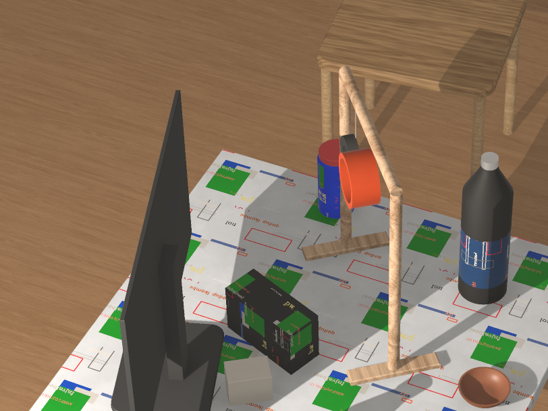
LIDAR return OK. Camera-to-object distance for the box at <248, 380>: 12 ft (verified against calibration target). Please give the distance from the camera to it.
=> That's given as 12 ft.
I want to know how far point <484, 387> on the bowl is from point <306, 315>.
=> I get 1.2 ft.
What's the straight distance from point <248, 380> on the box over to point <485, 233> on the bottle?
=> Straight line: 1.7 ft.
